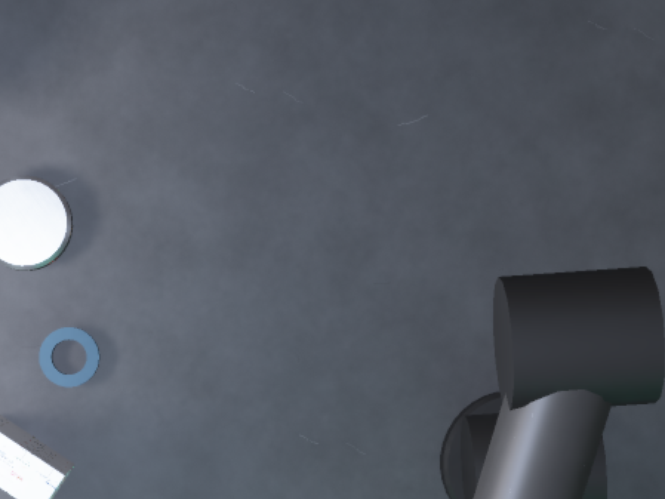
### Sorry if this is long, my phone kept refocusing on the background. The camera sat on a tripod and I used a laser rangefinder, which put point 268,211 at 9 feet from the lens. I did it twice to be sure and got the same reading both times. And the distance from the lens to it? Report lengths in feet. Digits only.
9

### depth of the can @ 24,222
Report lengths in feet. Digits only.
8.8

